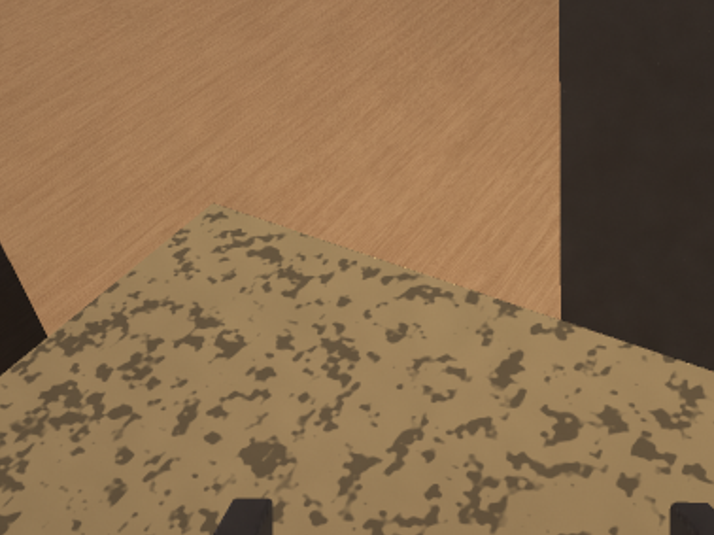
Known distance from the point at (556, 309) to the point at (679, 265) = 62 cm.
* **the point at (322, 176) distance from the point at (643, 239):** 96 cm
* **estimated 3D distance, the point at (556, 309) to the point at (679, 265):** 62 cm
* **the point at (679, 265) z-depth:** 54 cm
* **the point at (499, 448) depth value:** 19 cm
